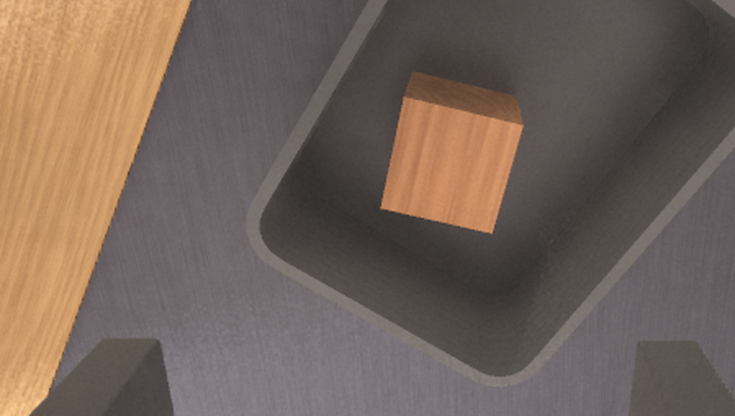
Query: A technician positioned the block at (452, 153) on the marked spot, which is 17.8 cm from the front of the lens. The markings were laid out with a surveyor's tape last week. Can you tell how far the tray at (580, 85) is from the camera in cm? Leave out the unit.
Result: 19.7
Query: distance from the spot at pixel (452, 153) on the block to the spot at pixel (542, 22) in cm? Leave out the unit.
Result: 4.7
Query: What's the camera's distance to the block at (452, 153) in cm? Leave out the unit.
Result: 17.8
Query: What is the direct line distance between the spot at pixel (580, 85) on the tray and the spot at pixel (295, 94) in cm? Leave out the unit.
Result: 8.1
